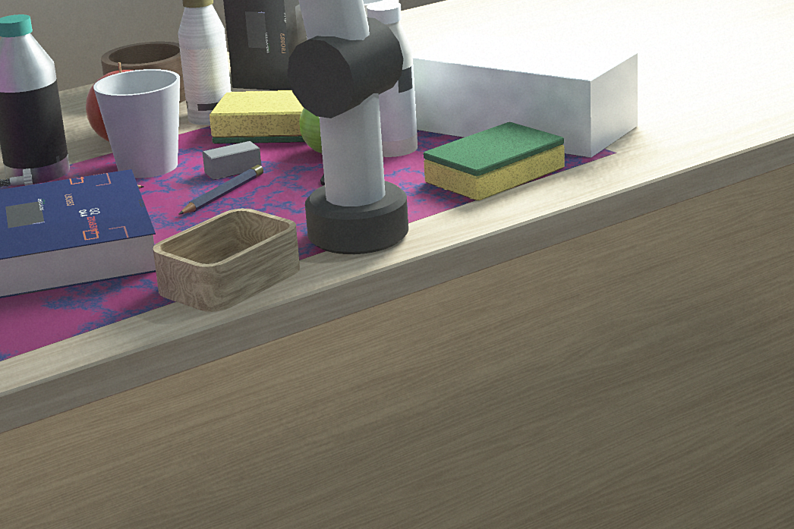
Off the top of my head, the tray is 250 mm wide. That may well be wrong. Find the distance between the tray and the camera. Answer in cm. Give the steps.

True size ≈ 11.2 cm
Opposite edges: (158, 291), (295, 228)
Size in pixels = √((295 - 158)² + (291 - 228)²) = 151 px
Focal length ≈ 1470 px
Distance = focal length · true size / size in pixels = 1470 · 11.2 / 151 = 109.0 cm
